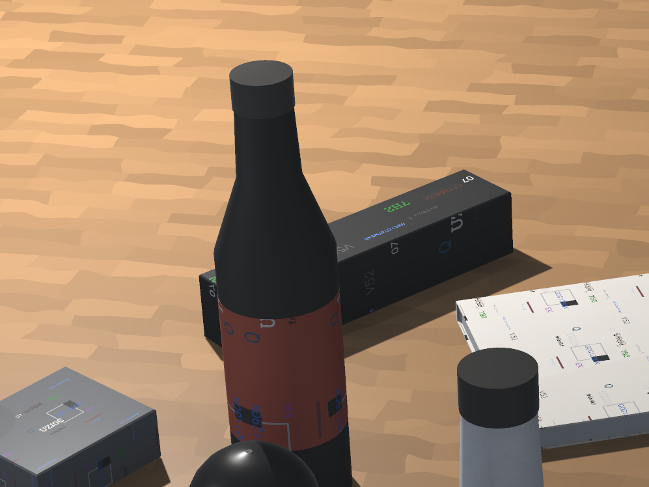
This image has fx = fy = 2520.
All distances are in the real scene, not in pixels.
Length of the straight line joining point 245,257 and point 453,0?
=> That's roughly 0.69 meters.
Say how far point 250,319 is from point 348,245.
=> I'd say 0.23 meters.
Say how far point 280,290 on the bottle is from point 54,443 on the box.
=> Roughly 0.16 meters.
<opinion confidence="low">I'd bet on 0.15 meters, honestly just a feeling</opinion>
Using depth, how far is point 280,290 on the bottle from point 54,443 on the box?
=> My estimate is 0.16 meters.
